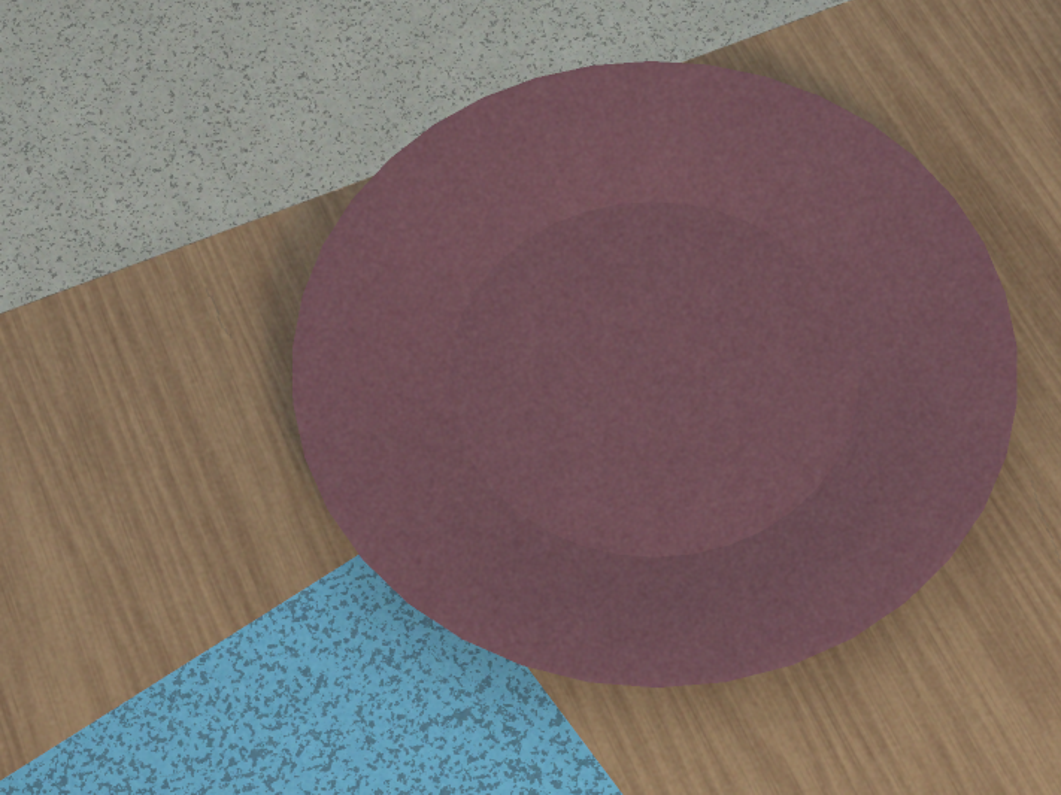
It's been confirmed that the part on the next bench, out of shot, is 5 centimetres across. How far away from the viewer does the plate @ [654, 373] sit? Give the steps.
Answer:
Actual size ≈ 25.7 cm
Edge pixels: (293, 374), (1016, 374)
Apparent size = 1016 - 293 = 723 px
Focal length ≈ 2170 px
Depth = focal length × actual size / apparent size = 2170 × 25.7 / 723 = 77.1 cm
